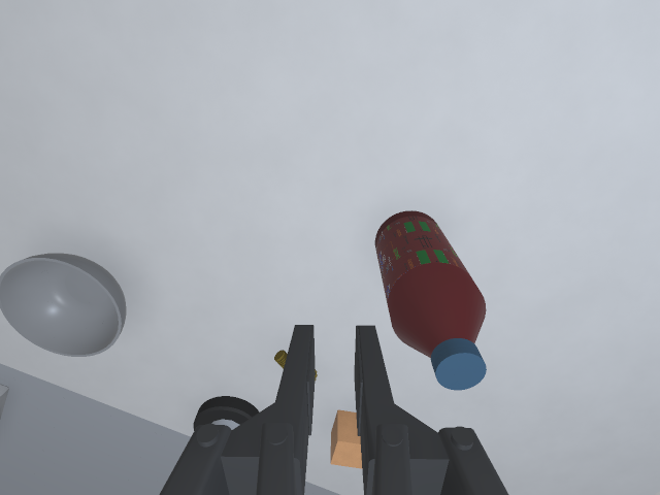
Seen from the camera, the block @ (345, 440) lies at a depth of 45.8 centimeters.
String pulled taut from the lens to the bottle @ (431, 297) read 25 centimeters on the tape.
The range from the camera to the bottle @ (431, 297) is 25 centimeters.
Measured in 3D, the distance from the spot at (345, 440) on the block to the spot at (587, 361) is 31.8 centimeters.
